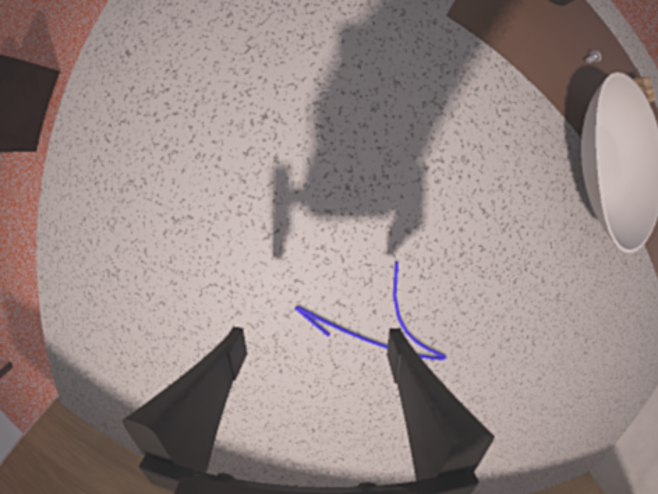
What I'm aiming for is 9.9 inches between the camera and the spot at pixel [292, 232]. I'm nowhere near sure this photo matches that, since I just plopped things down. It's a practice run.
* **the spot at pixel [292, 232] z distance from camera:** 7.9 inches
